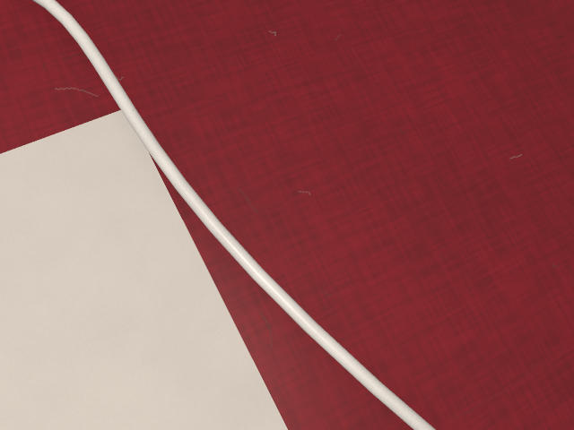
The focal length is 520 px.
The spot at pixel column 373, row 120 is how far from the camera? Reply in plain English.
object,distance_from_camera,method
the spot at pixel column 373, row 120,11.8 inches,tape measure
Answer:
Using the given value, 11.8 inches.
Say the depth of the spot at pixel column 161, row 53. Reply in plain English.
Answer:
The camera is 11.3 inches from the spot at pixel column 161, row 53.
